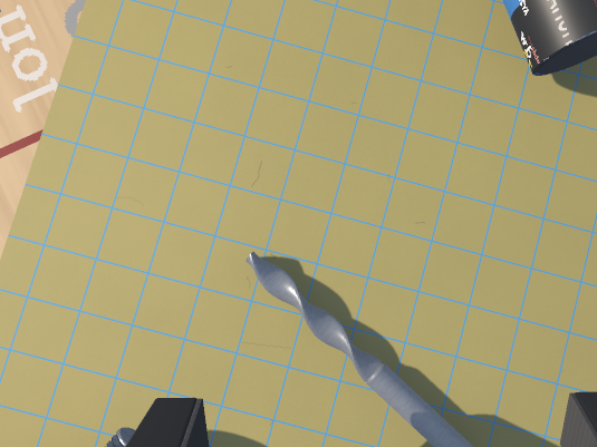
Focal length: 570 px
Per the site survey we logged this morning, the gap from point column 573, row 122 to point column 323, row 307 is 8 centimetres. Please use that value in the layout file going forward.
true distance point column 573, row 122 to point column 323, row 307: 8 centimetres
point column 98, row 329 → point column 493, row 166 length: 11 centimetres
